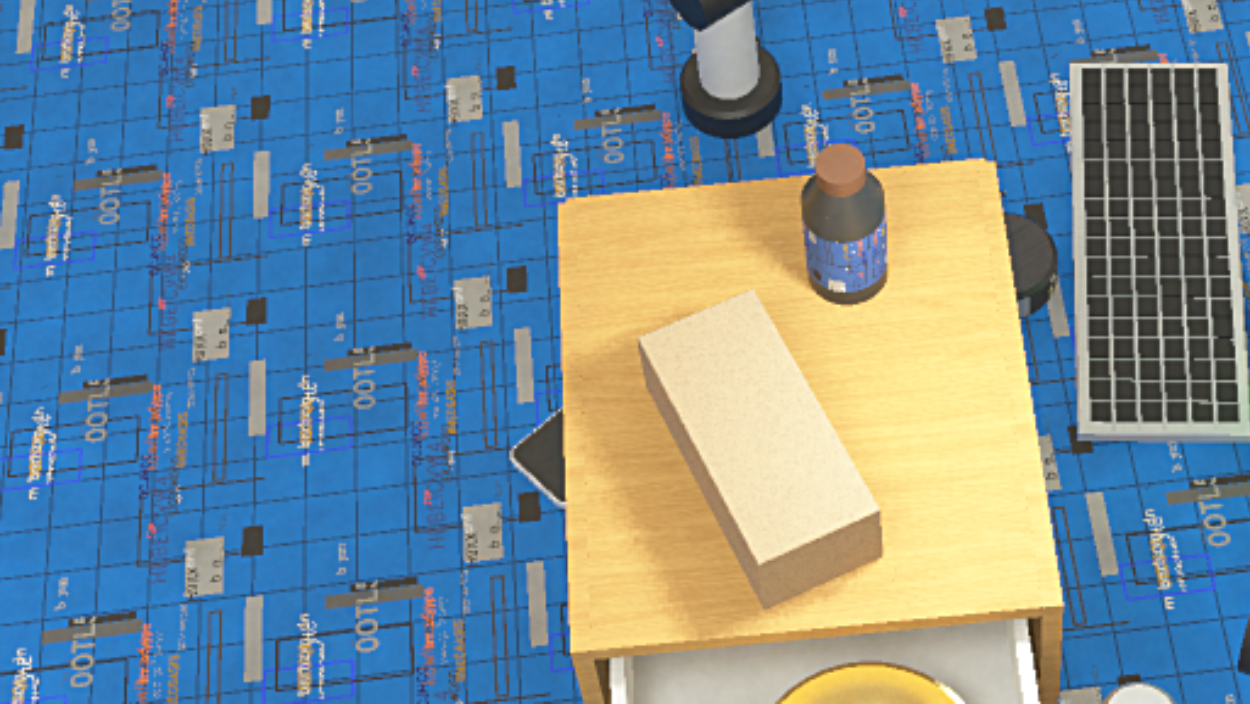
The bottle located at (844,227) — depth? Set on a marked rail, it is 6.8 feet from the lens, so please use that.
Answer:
Depth: 6.8 feet.
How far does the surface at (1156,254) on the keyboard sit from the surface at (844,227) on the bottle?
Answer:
It comes to 2.4 feet.
